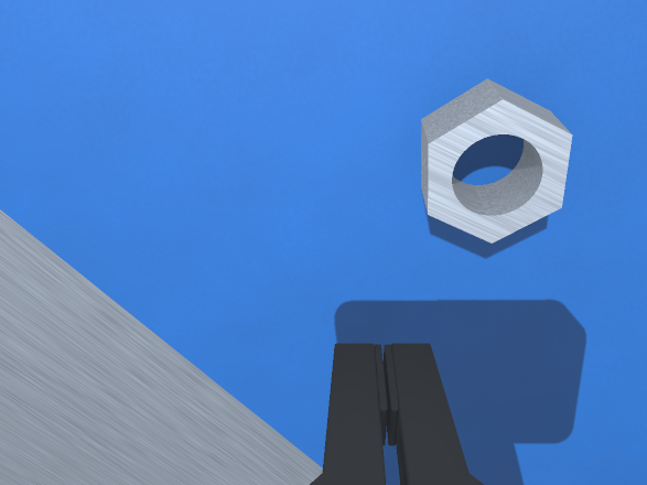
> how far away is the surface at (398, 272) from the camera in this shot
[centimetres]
13.5 cm
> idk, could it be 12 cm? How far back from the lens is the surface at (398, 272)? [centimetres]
13.5 cm
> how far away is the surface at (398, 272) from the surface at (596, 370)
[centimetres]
6.1 cm
